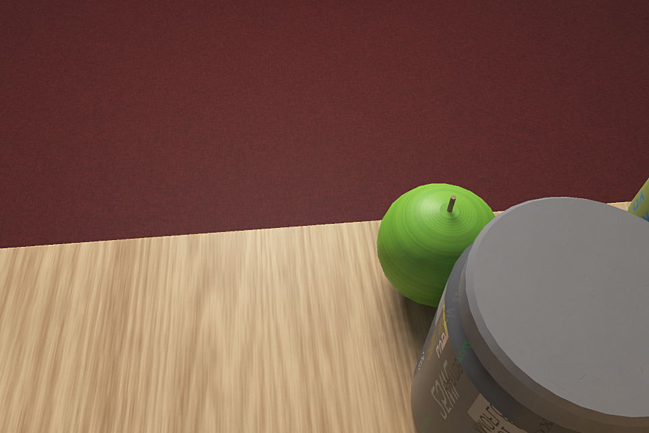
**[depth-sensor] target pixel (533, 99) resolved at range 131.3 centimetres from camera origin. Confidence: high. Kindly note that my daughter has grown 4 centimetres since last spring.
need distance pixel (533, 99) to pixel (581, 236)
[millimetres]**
1264 mm.

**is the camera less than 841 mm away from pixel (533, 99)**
No.

